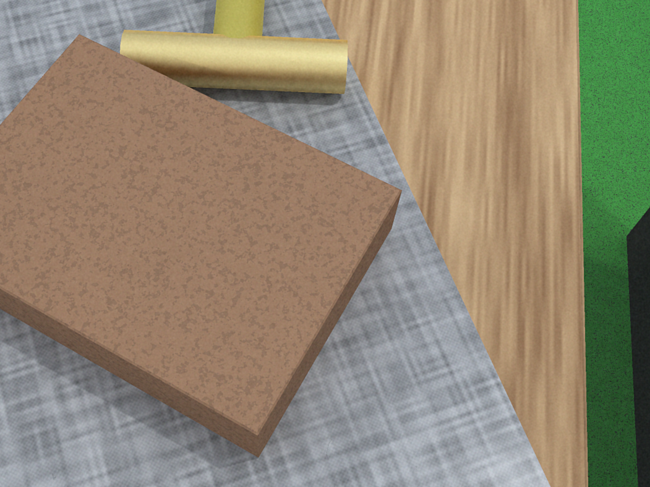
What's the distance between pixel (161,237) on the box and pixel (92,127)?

They're about 0.065 m apart.

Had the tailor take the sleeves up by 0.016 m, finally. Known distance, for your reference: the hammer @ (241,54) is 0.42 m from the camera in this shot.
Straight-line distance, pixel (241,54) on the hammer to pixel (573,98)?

I get 0.171 m.

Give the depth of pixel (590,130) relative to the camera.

Depth: 1.44 m.

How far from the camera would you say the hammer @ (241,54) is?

The camera is 0.42 m from the hammer @ (241,54).

